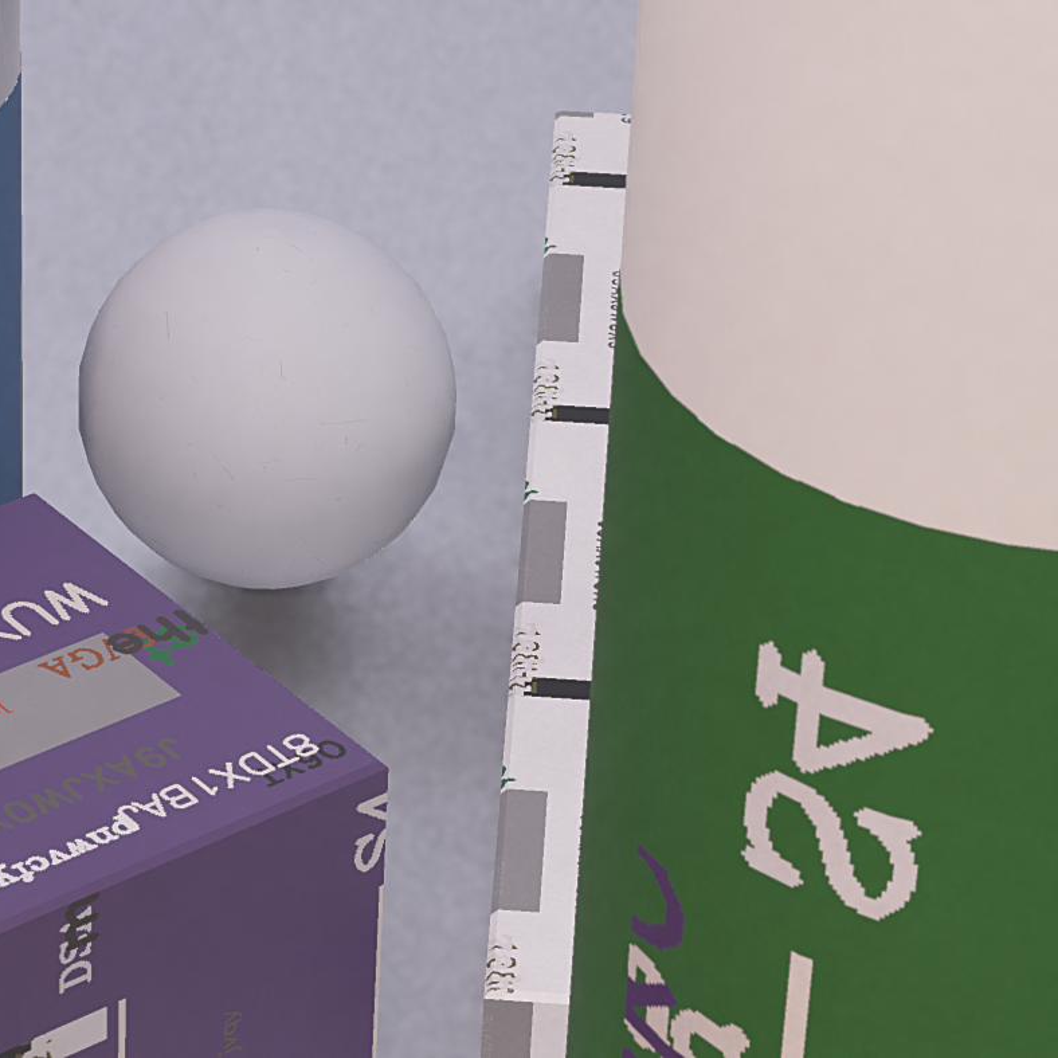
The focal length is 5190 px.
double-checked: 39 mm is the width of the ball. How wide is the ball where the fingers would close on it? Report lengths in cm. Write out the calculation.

Real size = 3.9 cm (your figure)
Answer: 3.9 cm
